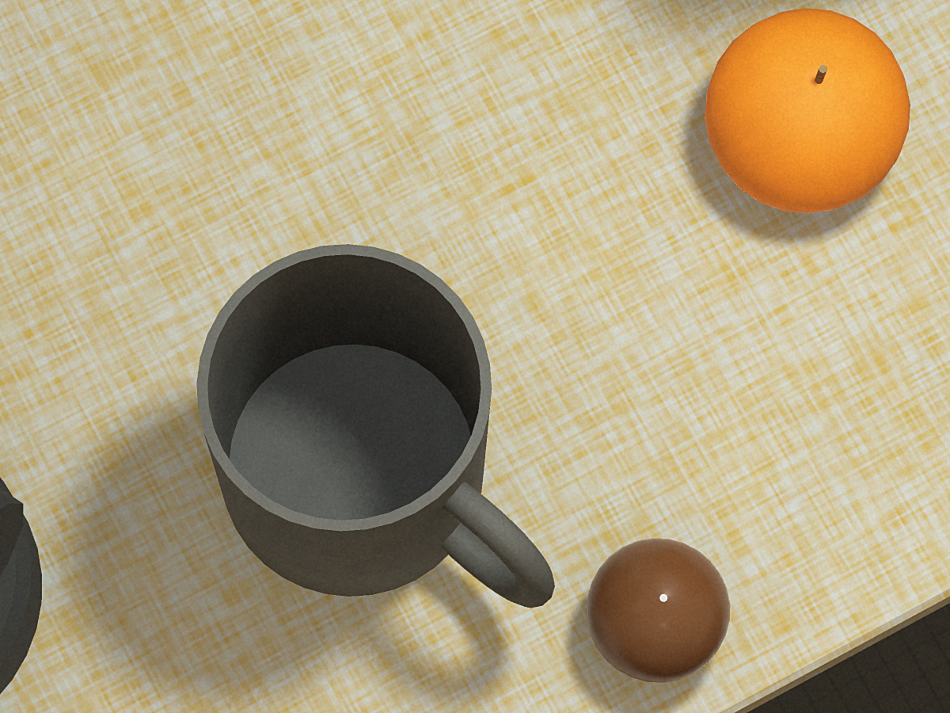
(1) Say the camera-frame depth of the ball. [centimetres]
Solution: 90.5 centimetres.
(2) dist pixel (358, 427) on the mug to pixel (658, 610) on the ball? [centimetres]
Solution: 11.5 centimetres.
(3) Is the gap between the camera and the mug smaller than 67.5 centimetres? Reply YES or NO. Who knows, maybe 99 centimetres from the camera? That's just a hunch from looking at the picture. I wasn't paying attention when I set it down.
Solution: NO.
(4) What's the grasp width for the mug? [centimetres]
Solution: 8.2 centimetres.
